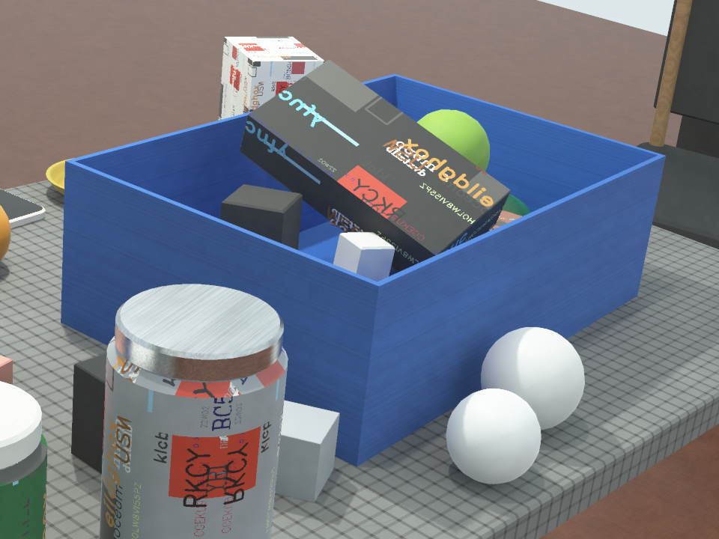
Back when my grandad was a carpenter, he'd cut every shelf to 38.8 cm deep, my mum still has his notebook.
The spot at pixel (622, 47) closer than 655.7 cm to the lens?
yes
